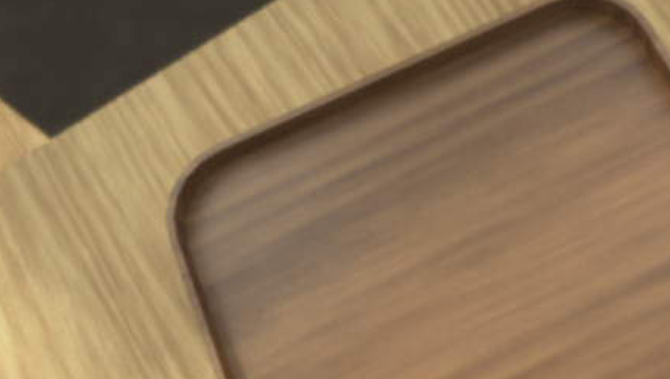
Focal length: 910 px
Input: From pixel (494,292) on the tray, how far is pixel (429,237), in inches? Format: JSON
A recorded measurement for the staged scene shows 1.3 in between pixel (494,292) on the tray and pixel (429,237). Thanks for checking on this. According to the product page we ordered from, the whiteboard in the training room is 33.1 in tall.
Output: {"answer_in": 1.3}
